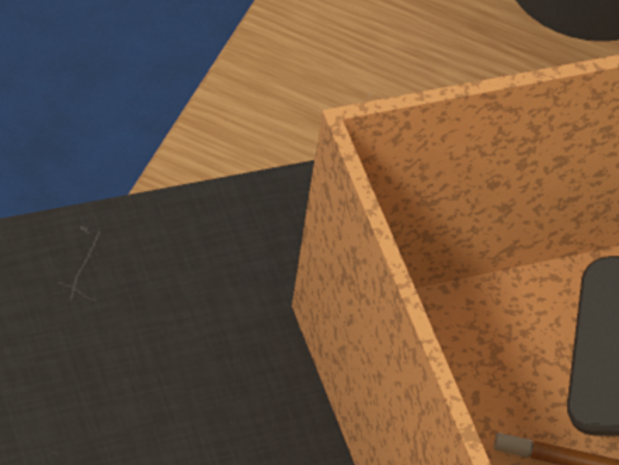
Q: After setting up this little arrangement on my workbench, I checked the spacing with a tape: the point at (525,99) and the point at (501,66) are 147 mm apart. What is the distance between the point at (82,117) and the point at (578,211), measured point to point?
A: Measured in 3D, the distance from the point at (82,117) to the point at (578,211) is 1144 mm.
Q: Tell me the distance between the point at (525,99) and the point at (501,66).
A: As the crow flies, the point at (525,99) to the point at (501,66) is 147 mm.
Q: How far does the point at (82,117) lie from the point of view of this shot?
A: The depth of the point at (82,117) is 2123 mm.
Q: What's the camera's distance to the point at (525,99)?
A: The depth at the point at (525,99) is 950 mm.
